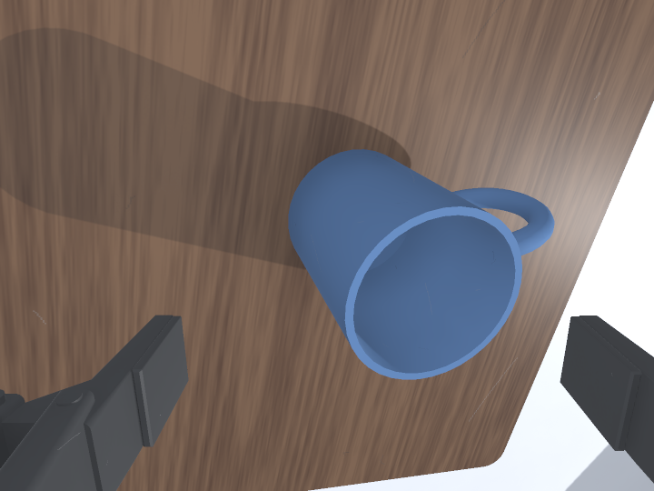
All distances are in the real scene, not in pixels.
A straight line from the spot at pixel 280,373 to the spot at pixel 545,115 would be 8 inches long.
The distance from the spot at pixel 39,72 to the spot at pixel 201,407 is 7 inches.
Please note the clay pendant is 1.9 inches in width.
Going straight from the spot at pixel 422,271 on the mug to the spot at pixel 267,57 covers 5 inches.
